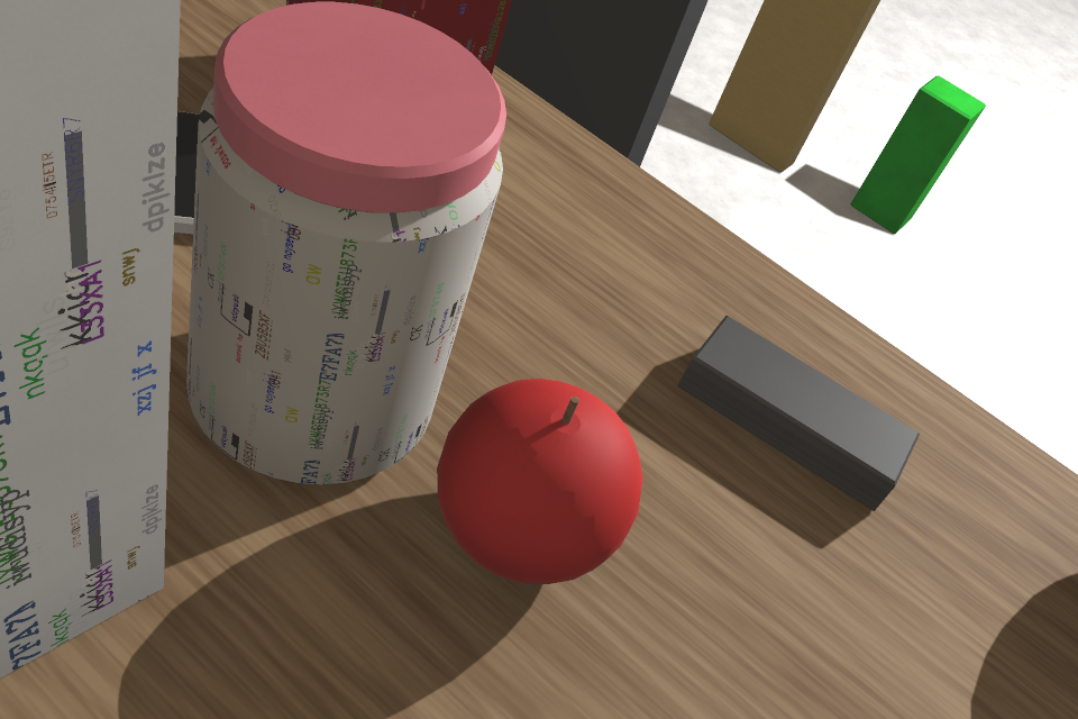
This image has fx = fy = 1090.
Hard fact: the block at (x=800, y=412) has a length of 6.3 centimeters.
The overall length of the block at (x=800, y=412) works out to 6.3 centimeters.
